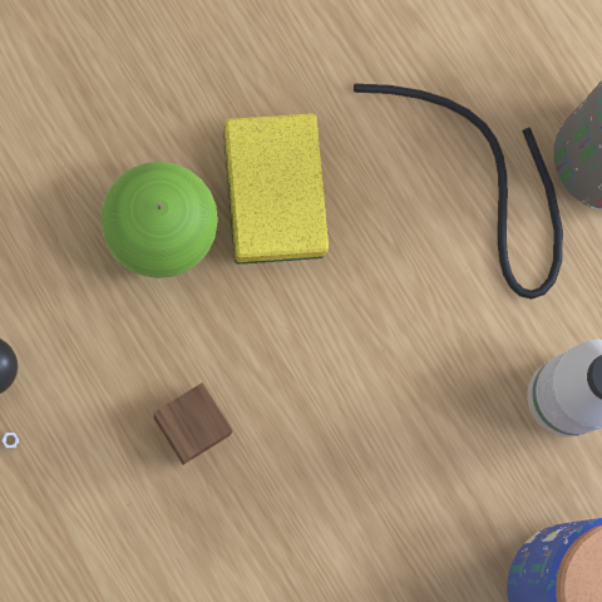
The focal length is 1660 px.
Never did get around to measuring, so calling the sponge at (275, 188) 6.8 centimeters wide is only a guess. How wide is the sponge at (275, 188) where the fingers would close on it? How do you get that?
Depth ≈ 110.2 cm
Edge pixels: (228, 192), (322, 184)
Apparent size = √((322 − 228)² + (192 − 184)²) = 94 px
Physical size = depth × apparent size / focal length = 110.2 × 94 / 1660 = 6.2 cm
